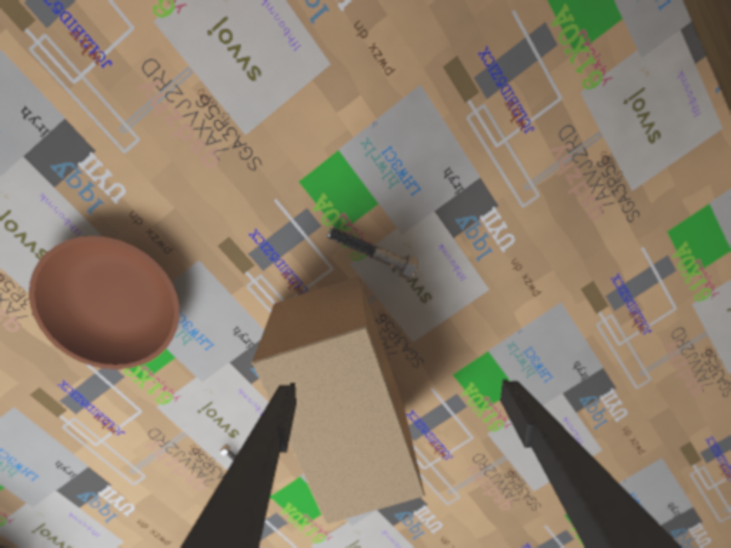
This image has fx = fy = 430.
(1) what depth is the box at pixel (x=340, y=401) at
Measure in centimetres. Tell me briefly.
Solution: The box at pixel (x=340, y=401) sits about 20.5 centimeters away.
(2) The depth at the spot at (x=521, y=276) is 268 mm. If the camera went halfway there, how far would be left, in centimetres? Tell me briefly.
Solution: Going by the figure you gave, it's 13.4 centimeters.
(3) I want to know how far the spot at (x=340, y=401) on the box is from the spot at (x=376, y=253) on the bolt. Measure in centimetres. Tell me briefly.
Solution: It comes to 8.6 centimeters.
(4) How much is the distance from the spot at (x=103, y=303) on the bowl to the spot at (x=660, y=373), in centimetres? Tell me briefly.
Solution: 36.2 centimeters
